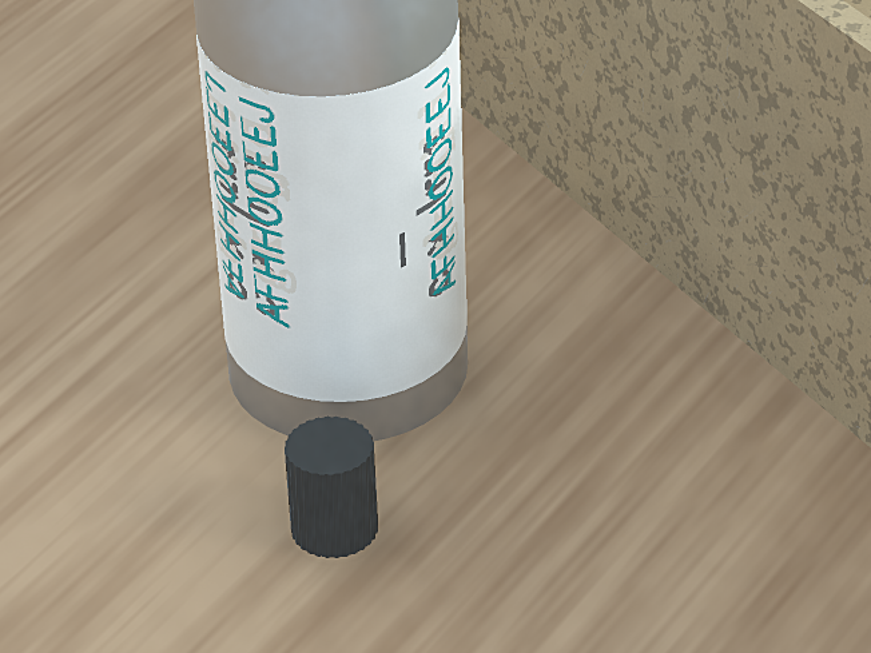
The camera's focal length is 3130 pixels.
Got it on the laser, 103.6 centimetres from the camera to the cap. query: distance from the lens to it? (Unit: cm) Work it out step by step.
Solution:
Distance = 103.6 cm, as given
So the depth is 103.6 cm.
